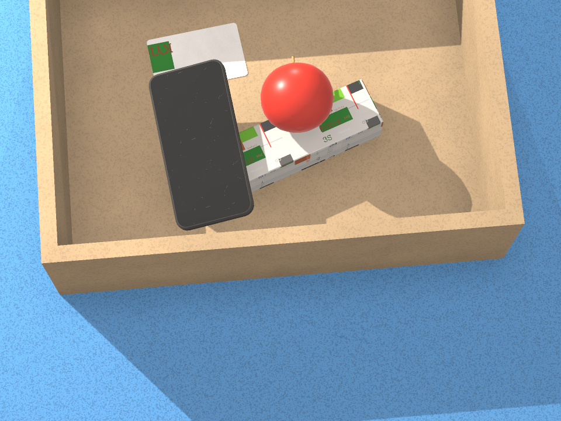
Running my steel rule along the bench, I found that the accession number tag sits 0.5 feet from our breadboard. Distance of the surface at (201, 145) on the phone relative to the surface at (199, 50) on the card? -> About 0.4 feet, straight-line.
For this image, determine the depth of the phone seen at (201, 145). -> 4.5 feet or so.
